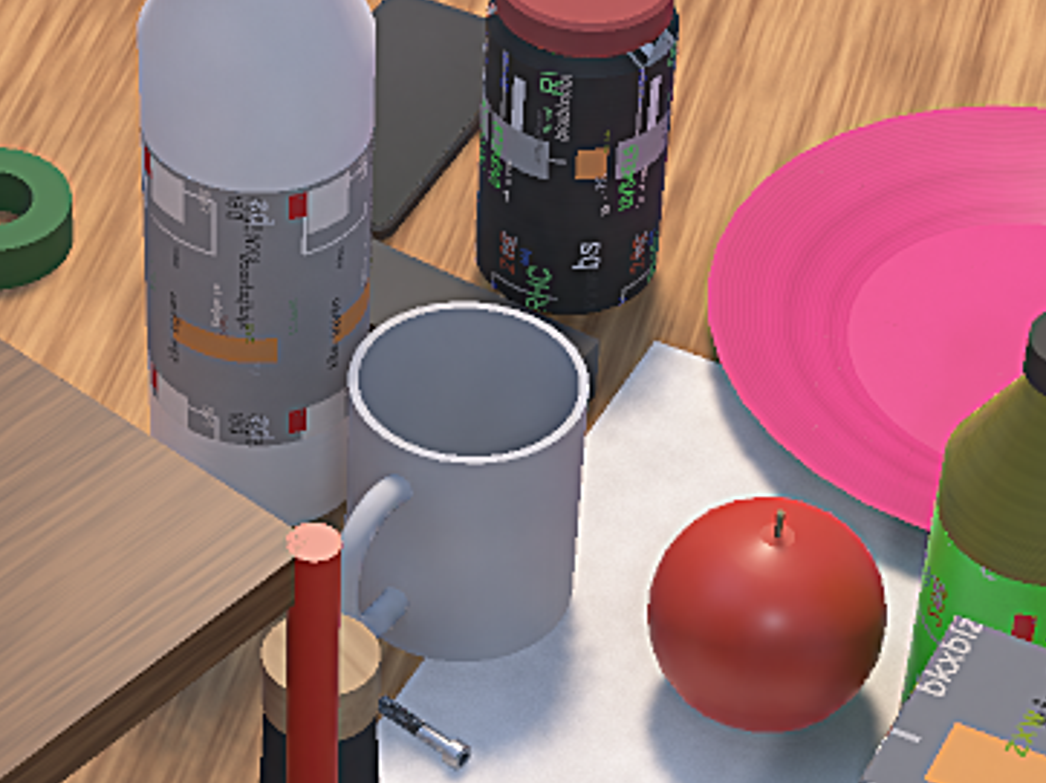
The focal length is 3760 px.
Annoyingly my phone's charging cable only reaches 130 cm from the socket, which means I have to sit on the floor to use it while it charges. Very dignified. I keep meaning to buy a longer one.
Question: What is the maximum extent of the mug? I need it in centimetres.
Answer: 11.9 centimetres

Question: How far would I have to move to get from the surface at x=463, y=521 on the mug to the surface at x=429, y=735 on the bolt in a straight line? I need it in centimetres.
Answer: 7.2 centimetres

